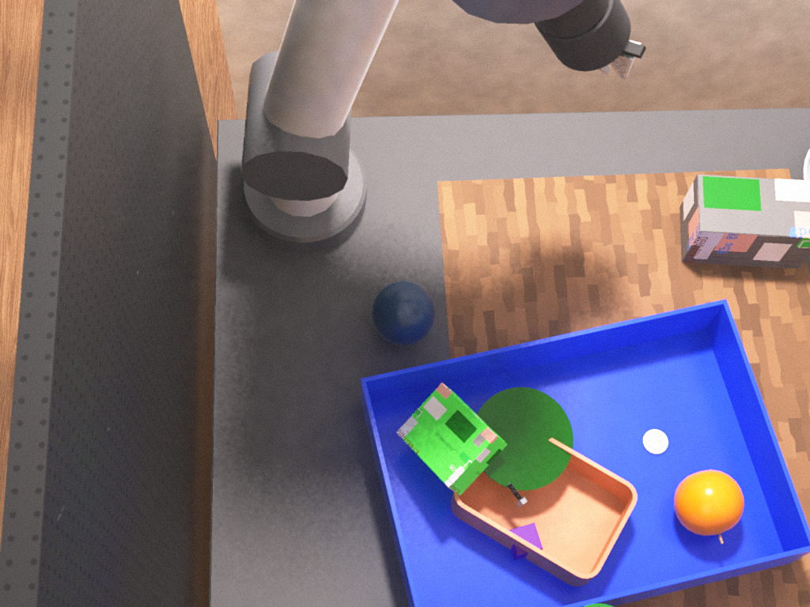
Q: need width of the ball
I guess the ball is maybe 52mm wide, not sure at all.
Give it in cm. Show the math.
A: Distance from the camera ≈ 125.9 cm
Edge pixels: (372, 312), (435, 312)
Span in pixels = 435 - 372 = 63 px
Focal length ≈ 1230 px
True span = distance from the camera × span in pixels / focal length = 125.9 × 63 / 1230 = 6.4 cm
